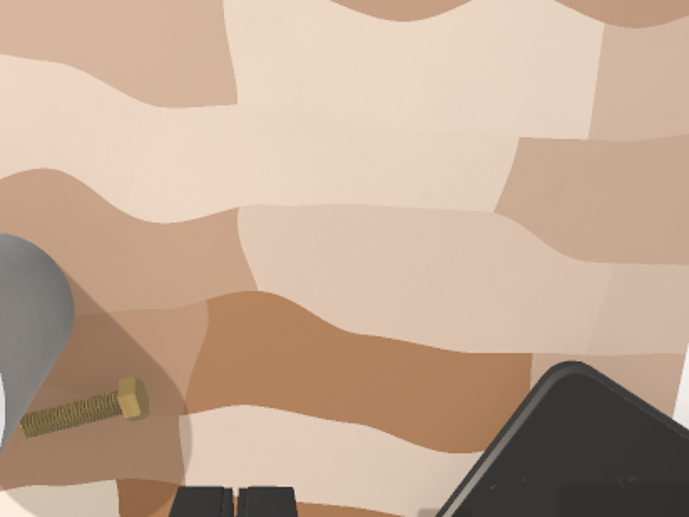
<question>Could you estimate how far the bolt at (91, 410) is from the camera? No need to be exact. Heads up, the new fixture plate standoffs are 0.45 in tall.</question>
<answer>around 10 in</answer>
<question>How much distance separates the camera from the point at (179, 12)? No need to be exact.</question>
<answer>around 9 in</answer>
